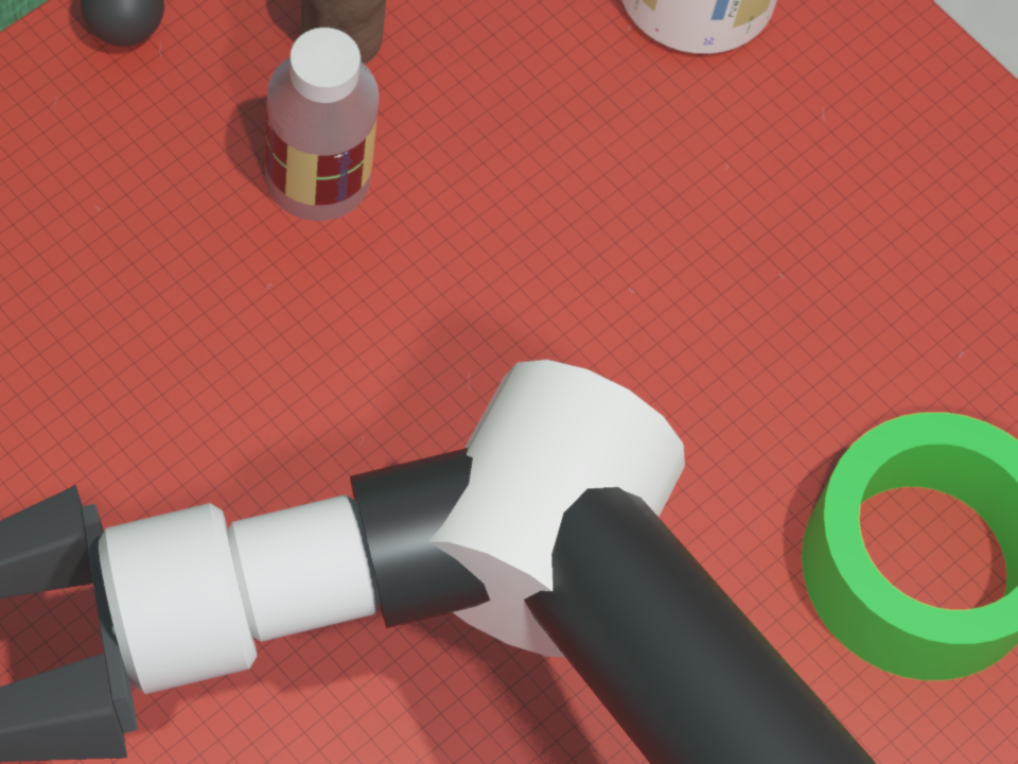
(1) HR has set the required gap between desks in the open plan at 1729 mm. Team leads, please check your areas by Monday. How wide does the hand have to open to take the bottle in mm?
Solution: 48
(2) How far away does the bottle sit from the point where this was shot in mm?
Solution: 1139
